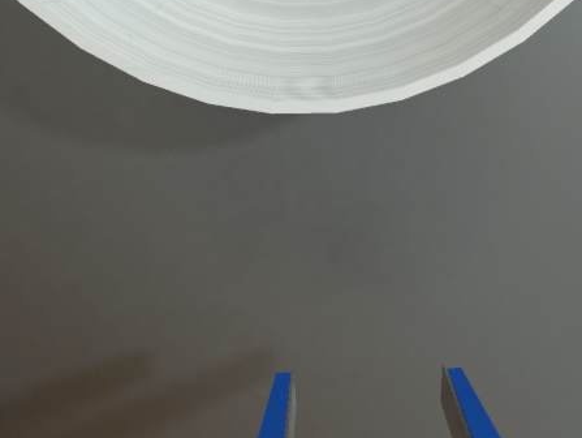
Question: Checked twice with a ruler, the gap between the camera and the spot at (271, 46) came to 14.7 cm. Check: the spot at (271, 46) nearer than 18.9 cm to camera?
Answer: Yes

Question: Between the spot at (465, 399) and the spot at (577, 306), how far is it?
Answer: I get 8.8 cm.

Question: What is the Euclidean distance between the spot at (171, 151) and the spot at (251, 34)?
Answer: It comes to 5.4 cm.

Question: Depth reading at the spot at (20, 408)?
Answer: The camera is 22.5 cm from the spot at (20, 408).

